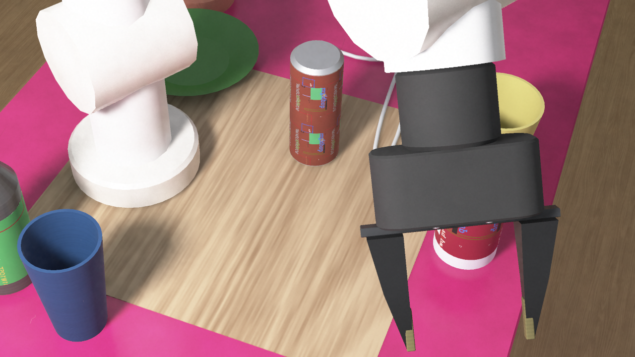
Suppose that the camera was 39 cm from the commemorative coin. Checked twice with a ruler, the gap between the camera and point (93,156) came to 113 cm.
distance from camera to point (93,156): 113 cm
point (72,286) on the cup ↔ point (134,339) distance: 12 cm
